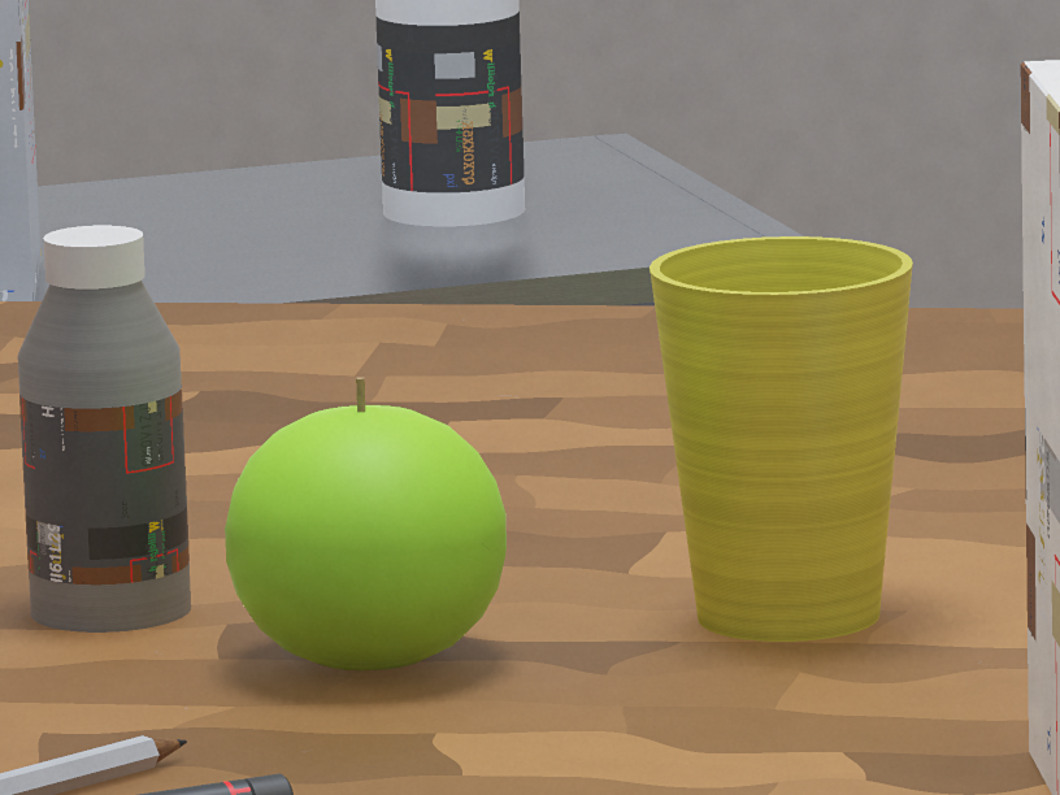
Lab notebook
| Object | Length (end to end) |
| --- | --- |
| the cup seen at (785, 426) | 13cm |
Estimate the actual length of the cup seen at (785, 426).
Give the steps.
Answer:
Actual size ~ 13.0 cm (given)
There's nothing to calculate: the length is 13.0 cm.
